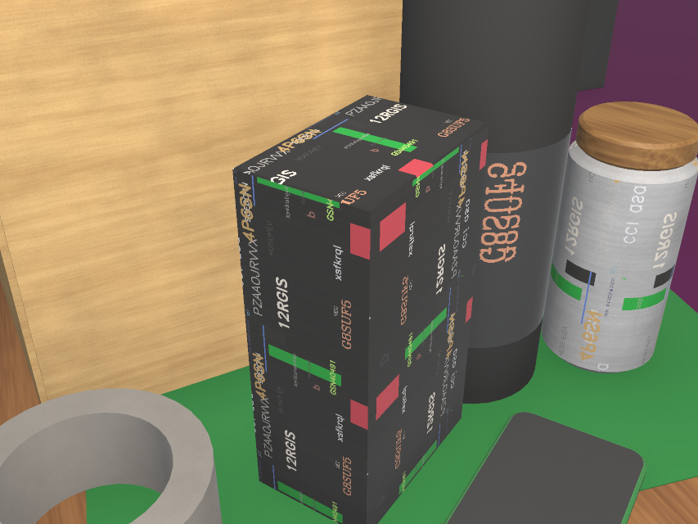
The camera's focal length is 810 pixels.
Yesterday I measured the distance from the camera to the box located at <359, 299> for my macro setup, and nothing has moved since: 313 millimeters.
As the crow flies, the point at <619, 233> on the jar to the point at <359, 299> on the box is 184 millimeters.
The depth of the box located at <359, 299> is 313 millimeters.
